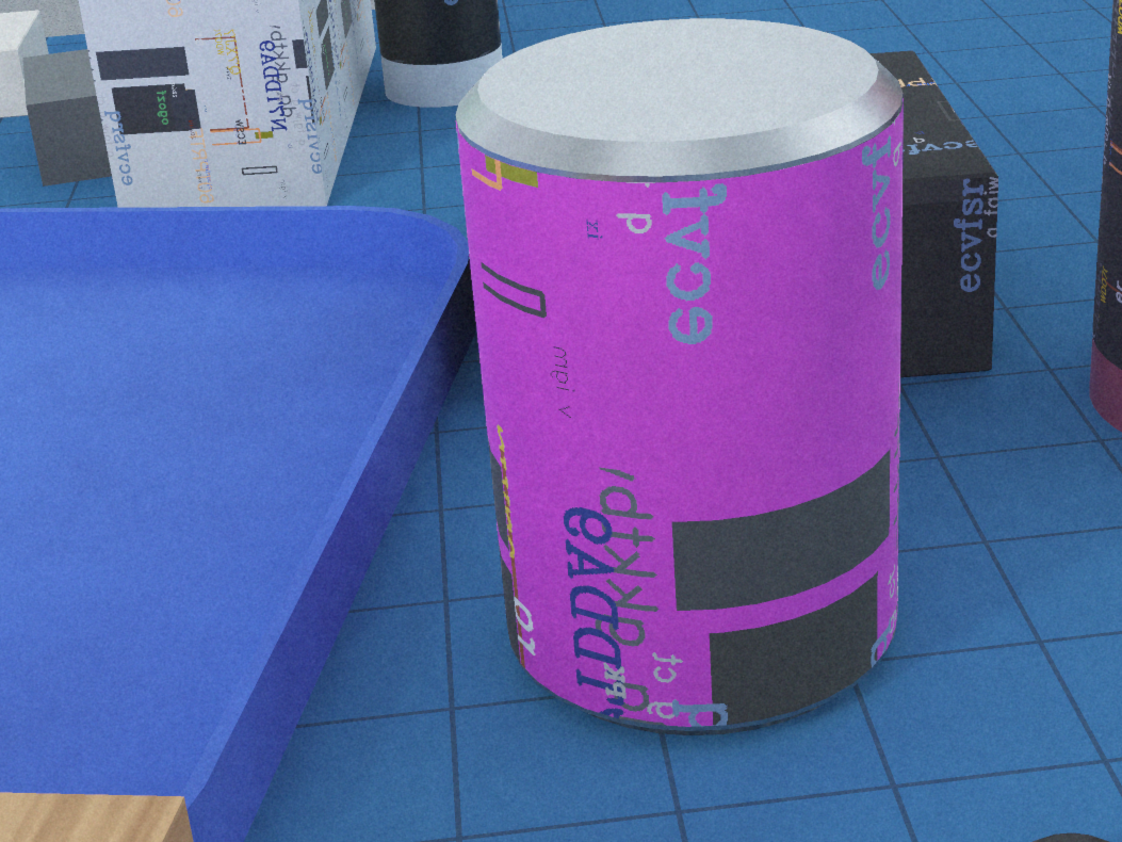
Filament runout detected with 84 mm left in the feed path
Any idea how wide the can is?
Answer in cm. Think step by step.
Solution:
Depth ≈ 32.6 cm
Endpoints: (482, 377), (899, 377)
Size in pixels = 899 - 482 = 417 px
Focal length ≈ 1920 px
Physical size = depth * size in pixels / focal length = 32.6 * 417 / 1920 = 7.1 cm
